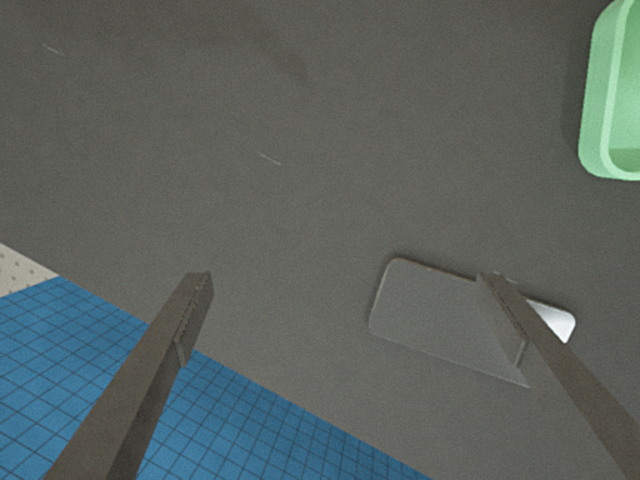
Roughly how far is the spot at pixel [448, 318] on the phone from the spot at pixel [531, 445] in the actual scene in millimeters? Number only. 148
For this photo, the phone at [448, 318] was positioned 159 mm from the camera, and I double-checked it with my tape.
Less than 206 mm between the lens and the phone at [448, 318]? Yes
